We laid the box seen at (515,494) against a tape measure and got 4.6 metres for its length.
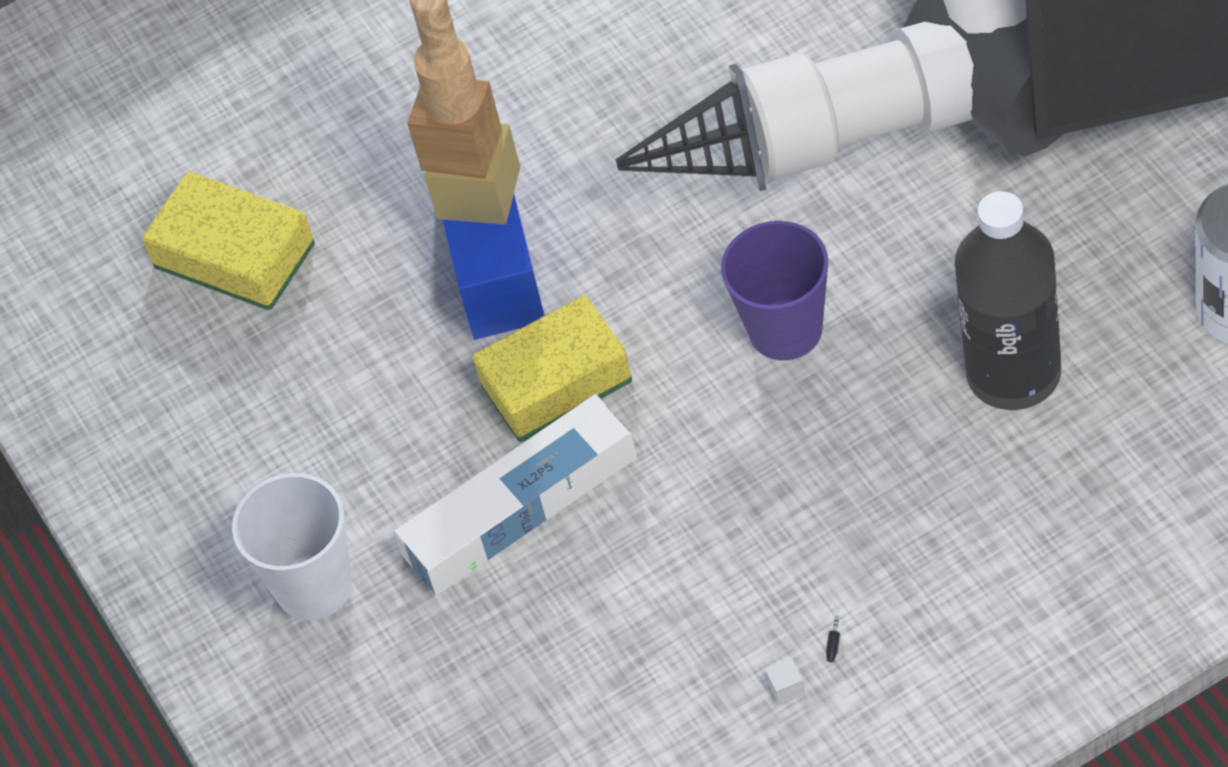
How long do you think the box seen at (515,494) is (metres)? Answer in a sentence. 4.6 metres can't be right. It looks like about 0.18 metres.
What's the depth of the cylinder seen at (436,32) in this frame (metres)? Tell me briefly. Looks like 2.55 metres.
